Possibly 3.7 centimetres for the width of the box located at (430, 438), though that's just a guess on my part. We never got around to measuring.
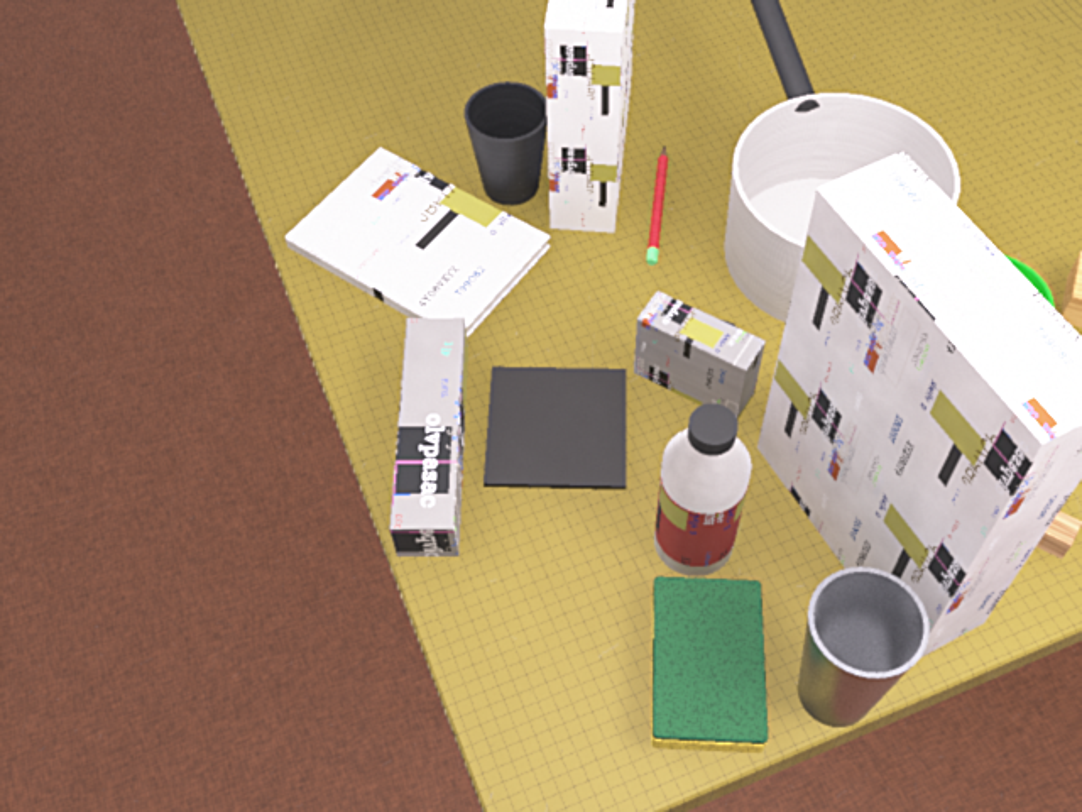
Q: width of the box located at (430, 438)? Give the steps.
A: Depth ≈ 88.4 cm
Edge pixels: (398, 435), (464, 438)
Span in the image = √((464 − 398)² + (438 − 435)²) = 66 px
Focal length ≈ 1240 px
Real span = depth × span in the image / focal length = 88.4 × 66 / 1240 = 4.7 cm
